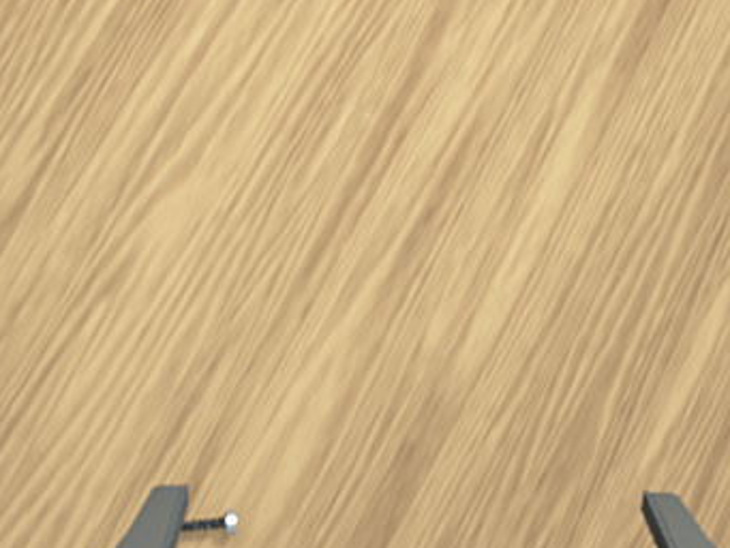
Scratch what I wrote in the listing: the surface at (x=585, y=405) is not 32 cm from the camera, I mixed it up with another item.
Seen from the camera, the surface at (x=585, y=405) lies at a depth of 43 cm.
